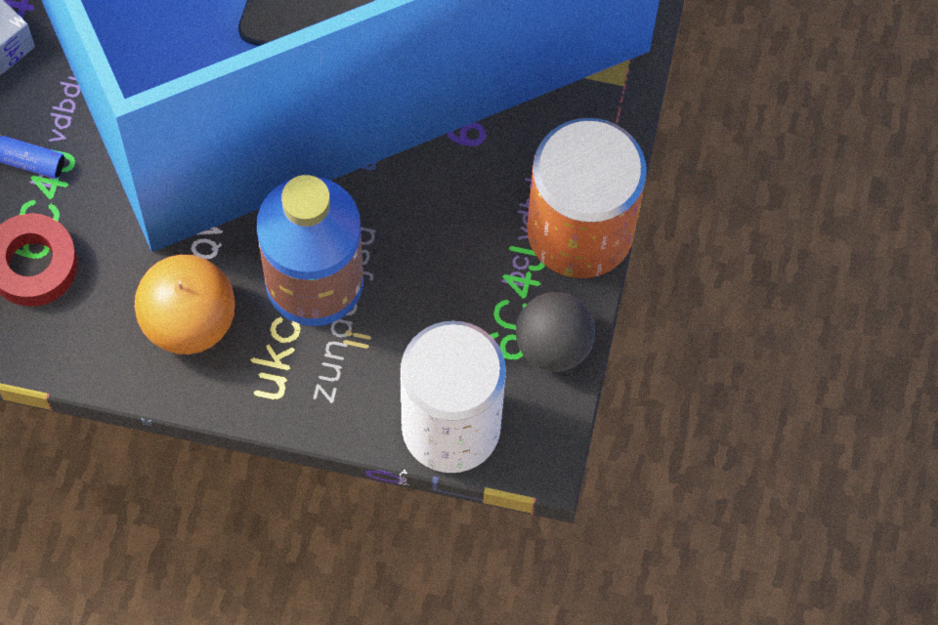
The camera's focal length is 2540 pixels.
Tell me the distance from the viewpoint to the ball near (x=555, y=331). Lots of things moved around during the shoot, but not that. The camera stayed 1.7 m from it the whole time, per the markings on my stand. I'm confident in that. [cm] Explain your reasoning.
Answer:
Depth = 170.0 cm (from the question)
There's nothing to calculate: the depth is 170.0 cm.
